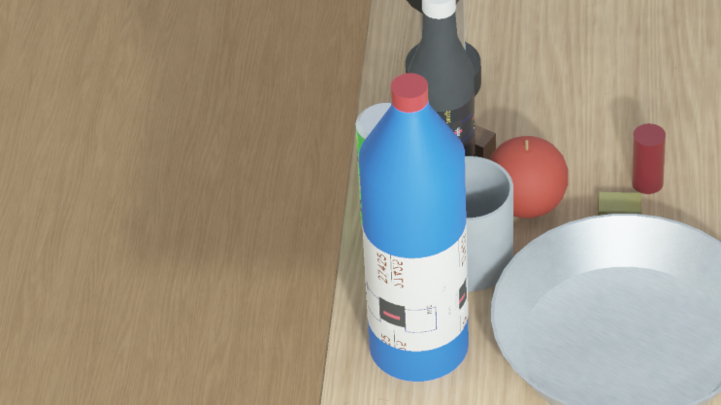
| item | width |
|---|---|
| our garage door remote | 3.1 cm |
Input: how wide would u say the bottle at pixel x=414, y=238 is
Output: Probably around 9 cm.
